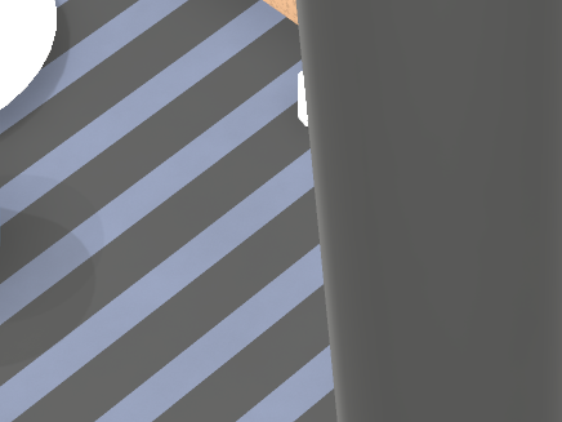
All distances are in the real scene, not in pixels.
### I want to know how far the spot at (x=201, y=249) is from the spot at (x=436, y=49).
701mm

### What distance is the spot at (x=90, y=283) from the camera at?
1277mm

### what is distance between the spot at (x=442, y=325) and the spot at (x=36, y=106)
719mm

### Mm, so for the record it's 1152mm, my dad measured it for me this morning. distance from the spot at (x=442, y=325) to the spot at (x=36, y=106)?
1152mm

